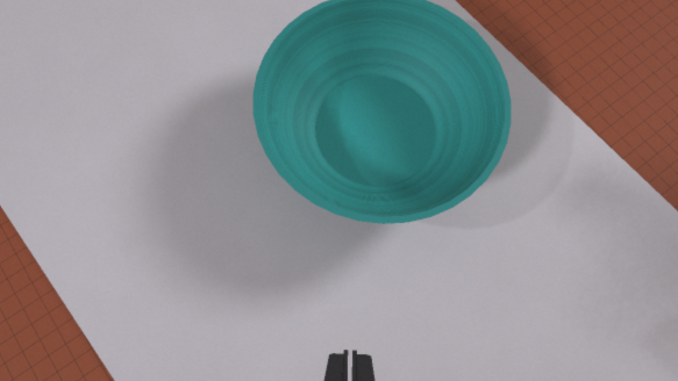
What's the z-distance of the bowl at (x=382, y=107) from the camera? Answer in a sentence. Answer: Relative to the camera, the bowl at (x=382, y=107) sits at a depth of 259 mm.
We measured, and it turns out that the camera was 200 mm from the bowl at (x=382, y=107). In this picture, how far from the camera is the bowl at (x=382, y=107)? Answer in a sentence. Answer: The camera sees the bowl at (x=382, y=107) at a depth of 200 mm.
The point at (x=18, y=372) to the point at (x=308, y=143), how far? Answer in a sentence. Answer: The vector from the point at (x=18, y=372) to the point at (x=308, y=143) has a length of 126 mm.
